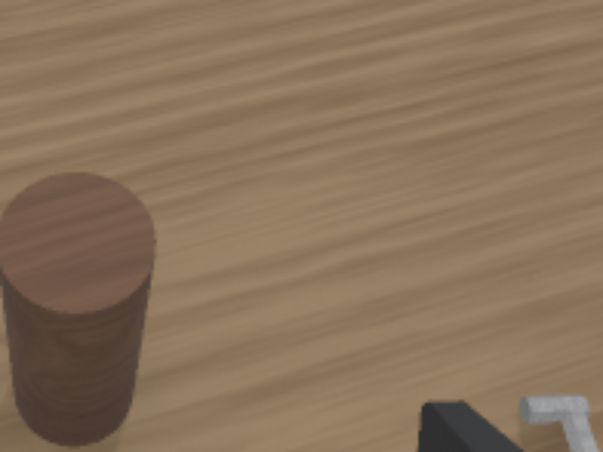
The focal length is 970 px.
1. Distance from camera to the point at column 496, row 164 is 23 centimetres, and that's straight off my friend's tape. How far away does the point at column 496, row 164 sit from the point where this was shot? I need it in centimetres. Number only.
23
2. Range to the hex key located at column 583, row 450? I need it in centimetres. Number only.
19.5
